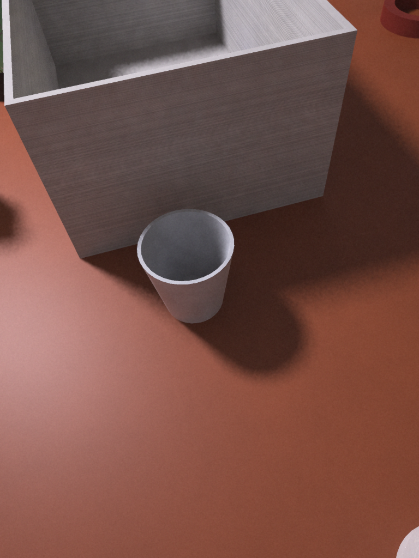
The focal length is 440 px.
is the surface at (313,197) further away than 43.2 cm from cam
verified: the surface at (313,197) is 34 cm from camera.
nope
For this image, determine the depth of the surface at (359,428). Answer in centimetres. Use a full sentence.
The depth of the surface at (359,428) is 24 cm.
